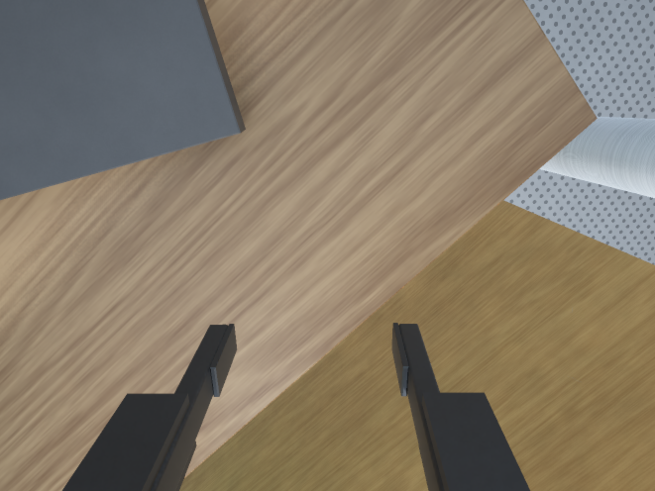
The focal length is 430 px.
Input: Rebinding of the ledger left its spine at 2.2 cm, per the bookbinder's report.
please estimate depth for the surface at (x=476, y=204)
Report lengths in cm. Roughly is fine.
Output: 33 cm.
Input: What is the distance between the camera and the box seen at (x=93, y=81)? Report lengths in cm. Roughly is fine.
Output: 24 cm.
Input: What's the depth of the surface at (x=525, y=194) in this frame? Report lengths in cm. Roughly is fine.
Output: 107 cm.
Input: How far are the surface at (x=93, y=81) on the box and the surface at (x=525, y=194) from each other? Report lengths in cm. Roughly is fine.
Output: 103 cm.
